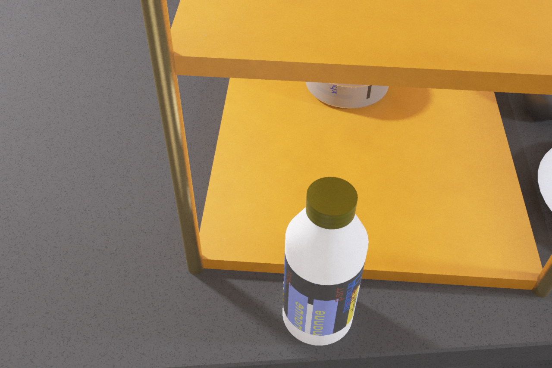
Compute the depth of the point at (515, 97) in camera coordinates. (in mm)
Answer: 620 mm
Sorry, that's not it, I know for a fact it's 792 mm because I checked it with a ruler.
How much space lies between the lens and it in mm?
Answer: 792 mm
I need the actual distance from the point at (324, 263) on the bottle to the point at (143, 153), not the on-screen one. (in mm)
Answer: 337 mm
